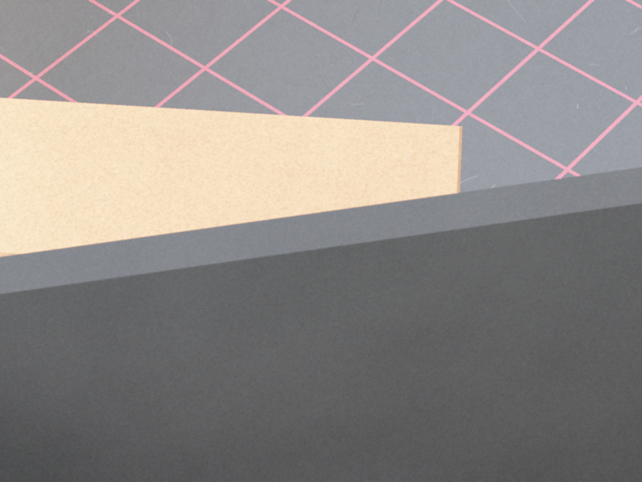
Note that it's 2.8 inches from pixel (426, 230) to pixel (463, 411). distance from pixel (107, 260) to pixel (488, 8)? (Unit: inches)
In the real scene, pixel (107, 260) and pixel (488, 8) are separated by 19 inches, point to point.
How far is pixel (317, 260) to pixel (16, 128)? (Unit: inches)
The segment joining pixel (317, 260) and pixel (16, 128) has a length of 10.5 inches.
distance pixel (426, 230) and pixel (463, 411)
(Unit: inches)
As the crow flies, pixel (426, 230) to pixel (463, 411) is 2.8 inches.
